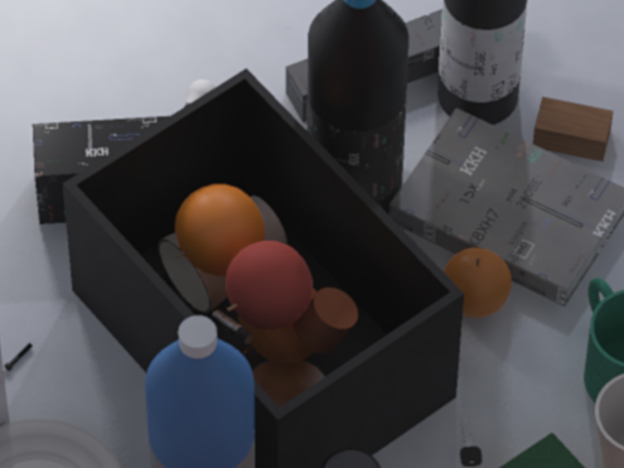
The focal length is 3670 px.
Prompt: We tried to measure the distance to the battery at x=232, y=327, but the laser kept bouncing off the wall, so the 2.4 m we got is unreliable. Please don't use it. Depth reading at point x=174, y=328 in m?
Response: 3.12 m.

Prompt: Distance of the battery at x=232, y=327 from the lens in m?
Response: 3.18 m.

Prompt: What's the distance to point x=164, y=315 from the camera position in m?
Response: 3.12 m.

